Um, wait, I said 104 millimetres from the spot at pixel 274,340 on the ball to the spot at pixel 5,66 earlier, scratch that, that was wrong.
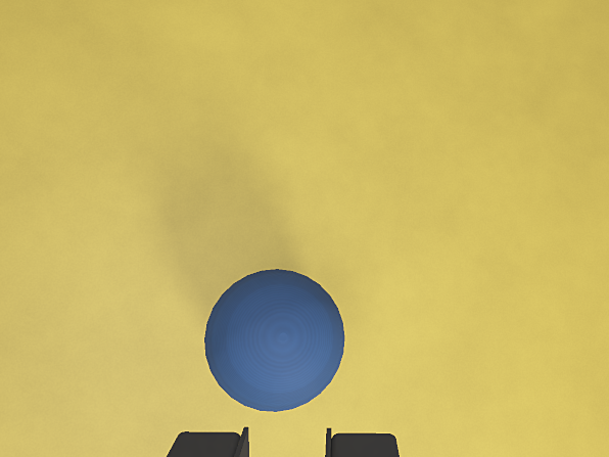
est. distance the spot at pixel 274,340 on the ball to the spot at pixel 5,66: 185 millimetres
